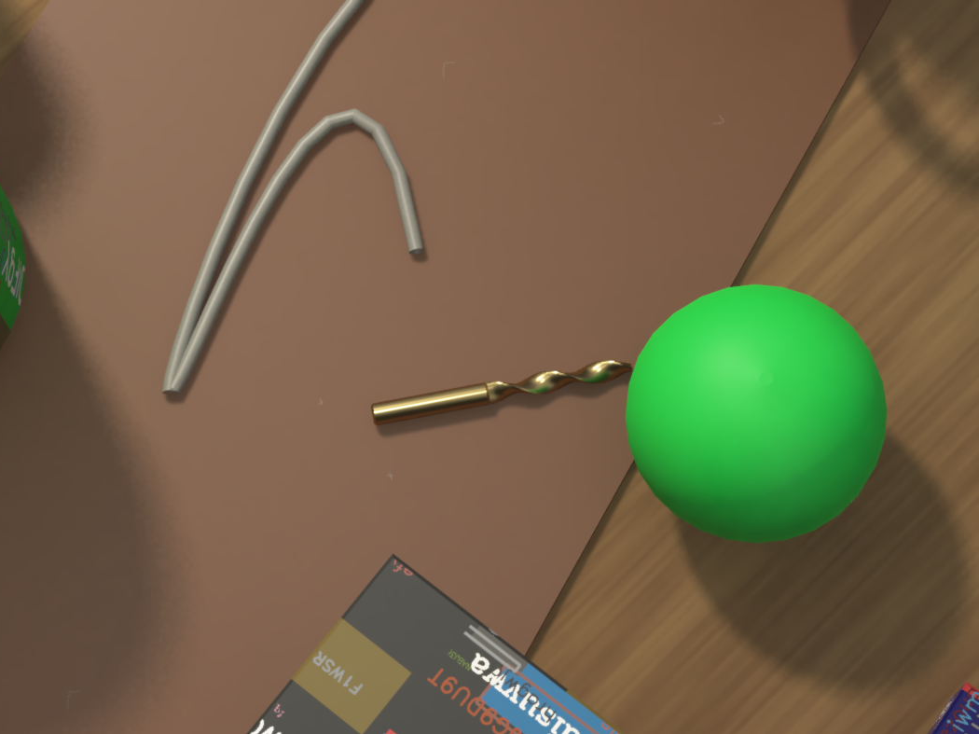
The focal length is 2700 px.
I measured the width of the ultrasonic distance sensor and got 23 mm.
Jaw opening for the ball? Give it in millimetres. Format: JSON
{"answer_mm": 65}
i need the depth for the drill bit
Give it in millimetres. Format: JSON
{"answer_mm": 735}
